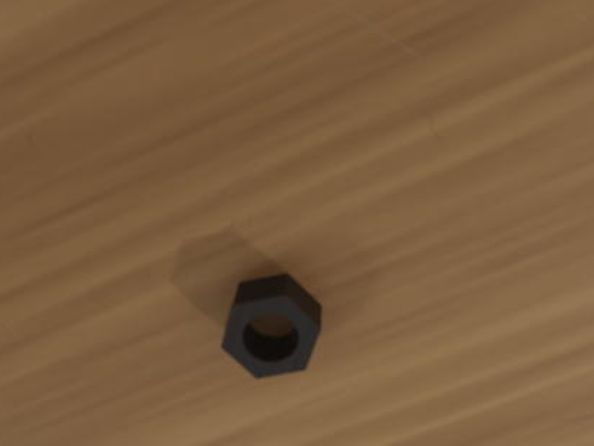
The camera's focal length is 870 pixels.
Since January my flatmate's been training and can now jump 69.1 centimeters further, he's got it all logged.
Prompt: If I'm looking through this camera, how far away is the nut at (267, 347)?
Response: 19.6 centimeters

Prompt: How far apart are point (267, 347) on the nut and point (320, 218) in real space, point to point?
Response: 3.2 centimeters

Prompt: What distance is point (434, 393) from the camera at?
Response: 20.5 centimeters

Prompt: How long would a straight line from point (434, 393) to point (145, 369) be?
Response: 6.8 centimeters

